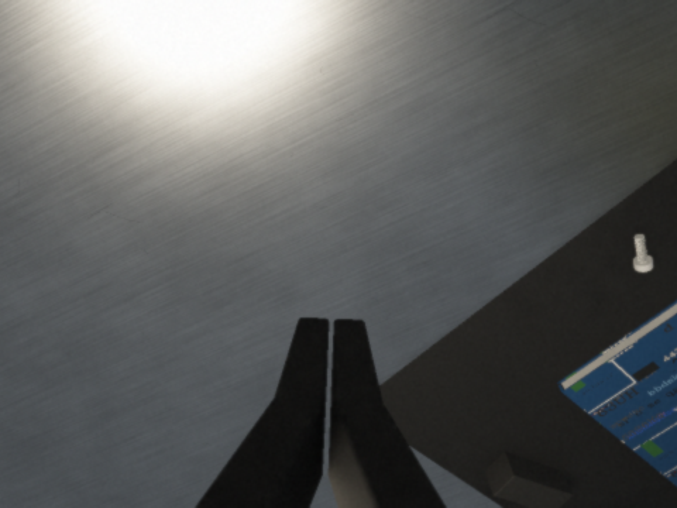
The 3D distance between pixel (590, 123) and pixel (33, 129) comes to 0.309 m.
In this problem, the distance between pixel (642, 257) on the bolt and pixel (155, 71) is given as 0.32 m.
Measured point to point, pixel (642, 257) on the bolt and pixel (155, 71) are 0.32 m apart.
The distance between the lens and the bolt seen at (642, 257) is 0.409 m.
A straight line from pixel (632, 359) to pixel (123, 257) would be 0.361 m long.
